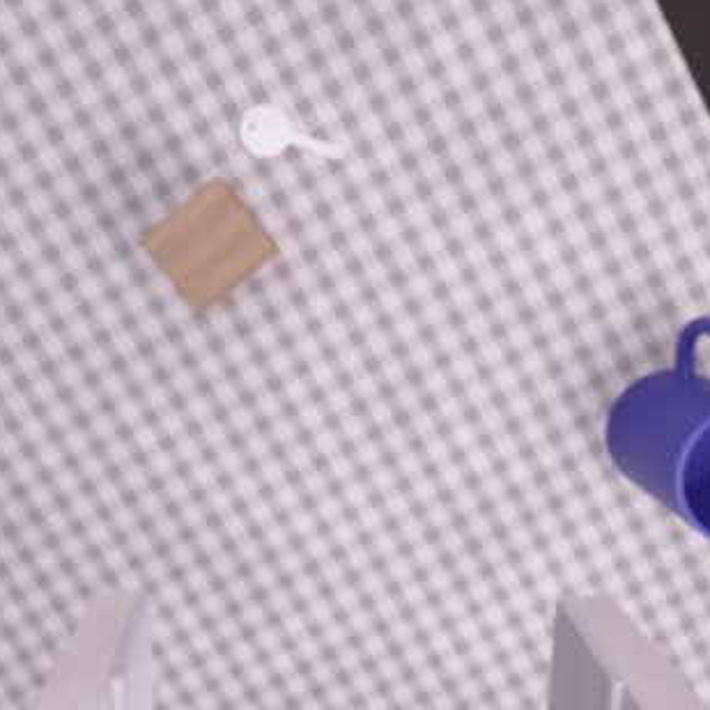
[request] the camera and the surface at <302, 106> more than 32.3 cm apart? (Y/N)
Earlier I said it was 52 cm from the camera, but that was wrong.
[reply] Y
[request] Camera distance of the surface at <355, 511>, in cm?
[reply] About 47.2 cm
